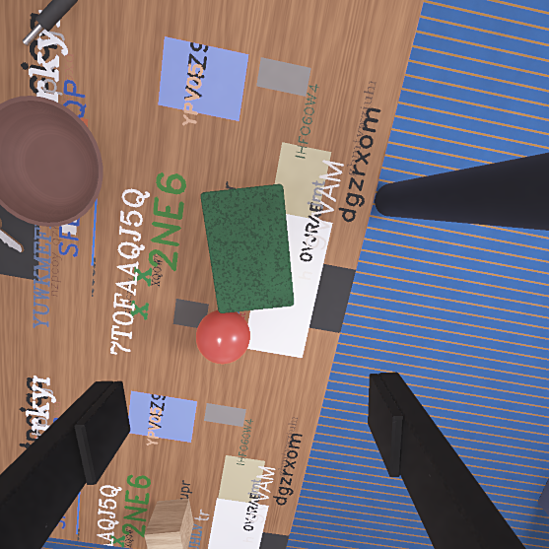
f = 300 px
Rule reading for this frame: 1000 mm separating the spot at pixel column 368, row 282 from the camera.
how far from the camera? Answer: 1000 mm
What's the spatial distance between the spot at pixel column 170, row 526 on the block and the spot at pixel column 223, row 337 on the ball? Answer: ~224 mm
